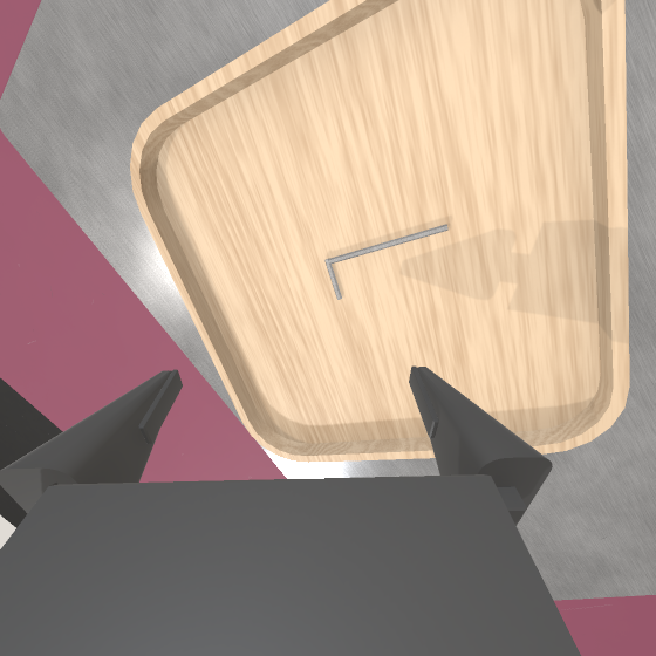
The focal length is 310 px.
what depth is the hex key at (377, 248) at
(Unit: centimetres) 19 centimeters.
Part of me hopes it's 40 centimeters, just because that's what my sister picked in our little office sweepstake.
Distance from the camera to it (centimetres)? 19 centimeters.
